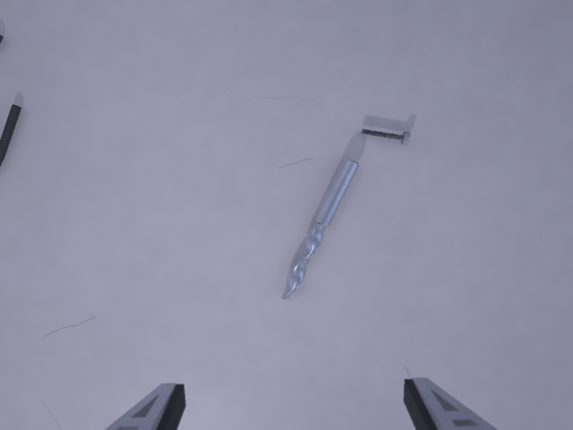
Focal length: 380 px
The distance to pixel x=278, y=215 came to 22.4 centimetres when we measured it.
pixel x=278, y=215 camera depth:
22.4 centimetres
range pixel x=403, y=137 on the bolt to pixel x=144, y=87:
14.5 centimetres
